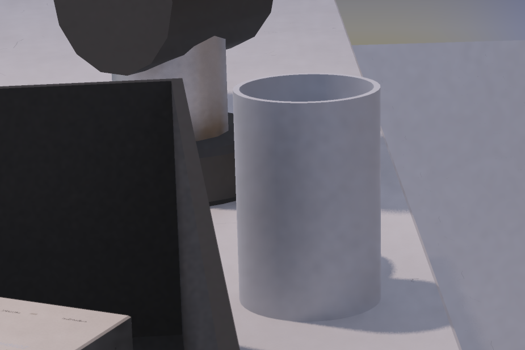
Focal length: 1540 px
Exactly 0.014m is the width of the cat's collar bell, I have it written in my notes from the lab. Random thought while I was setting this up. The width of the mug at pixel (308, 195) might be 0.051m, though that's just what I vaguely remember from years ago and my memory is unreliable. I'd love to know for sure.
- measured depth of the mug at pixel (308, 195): 0.7m
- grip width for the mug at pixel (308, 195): 0.068m
